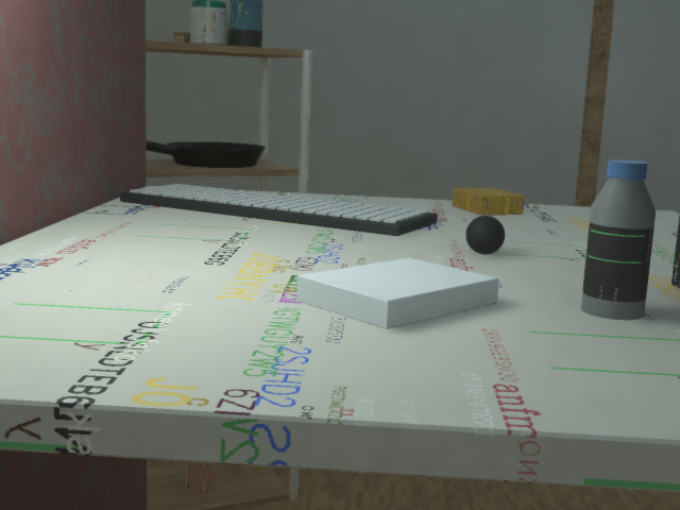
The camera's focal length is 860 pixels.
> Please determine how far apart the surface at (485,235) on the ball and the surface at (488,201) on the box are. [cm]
33.1 centimetres.
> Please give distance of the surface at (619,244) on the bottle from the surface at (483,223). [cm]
25.6 centimetres.
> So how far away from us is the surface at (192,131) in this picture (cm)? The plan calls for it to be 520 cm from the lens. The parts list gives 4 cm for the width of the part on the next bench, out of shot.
492.5 centimetres.
